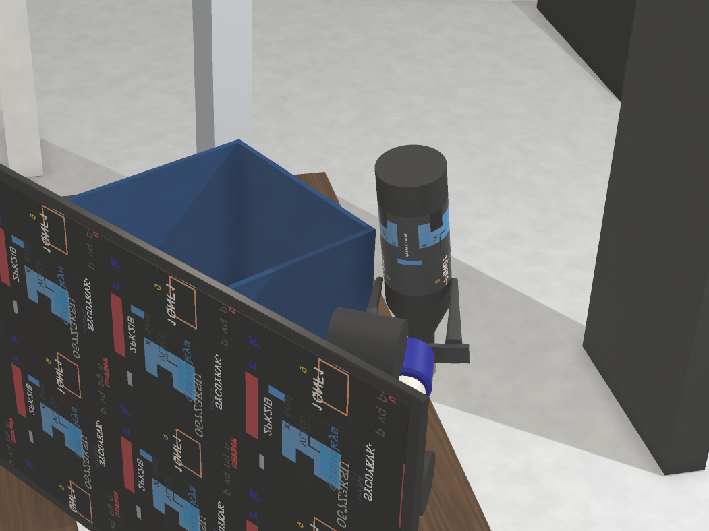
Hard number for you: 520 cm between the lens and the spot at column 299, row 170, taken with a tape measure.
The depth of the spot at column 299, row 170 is 520 cm.
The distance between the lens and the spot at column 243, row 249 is 239.5 cm.
